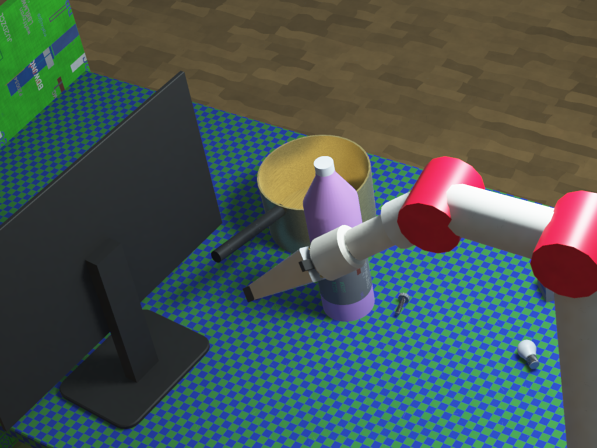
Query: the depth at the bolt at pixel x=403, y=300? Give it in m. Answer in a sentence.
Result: The depth is 2.37 meters.
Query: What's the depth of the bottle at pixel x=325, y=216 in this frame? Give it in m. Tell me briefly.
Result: Around 2.22 meters.
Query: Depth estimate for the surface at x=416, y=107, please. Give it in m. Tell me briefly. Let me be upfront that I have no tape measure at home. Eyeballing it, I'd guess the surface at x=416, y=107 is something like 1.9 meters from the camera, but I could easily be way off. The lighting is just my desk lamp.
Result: Depth: 3.84 meters.
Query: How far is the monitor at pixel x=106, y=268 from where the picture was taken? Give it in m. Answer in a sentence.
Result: The monitor at pixel x=106, y=268 sits about 2.17 meters away.
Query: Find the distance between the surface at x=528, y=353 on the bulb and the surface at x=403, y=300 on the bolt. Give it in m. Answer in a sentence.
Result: I'd say 0.24 meters.
